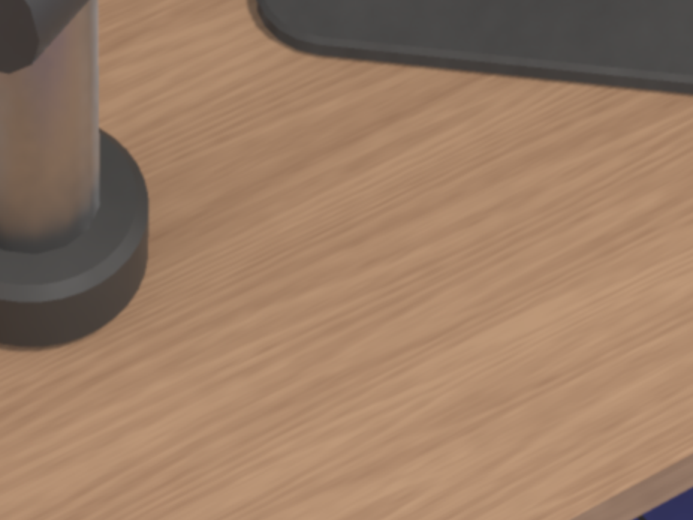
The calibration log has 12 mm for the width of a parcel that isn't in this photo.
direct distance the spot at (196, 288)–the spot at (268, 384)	45 mm
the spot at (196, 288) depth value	1032 mm
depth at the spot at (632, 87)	1090 mm
